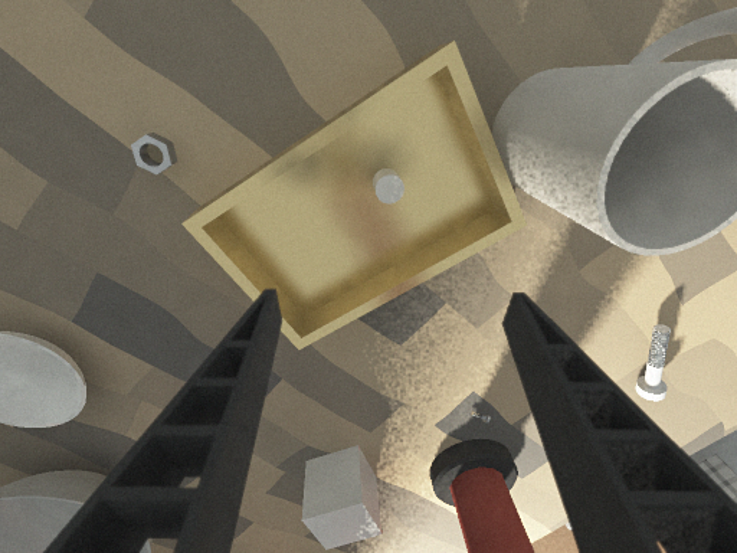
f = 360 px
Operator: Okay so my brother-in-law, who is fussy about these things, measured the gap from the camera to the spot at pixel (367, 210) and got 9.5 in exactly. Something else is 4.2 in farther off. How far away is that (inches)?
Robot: 13.7 in
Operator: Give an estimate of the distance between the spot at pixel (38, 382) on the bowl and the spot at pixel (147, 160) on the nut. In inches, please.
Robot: 8.3 in
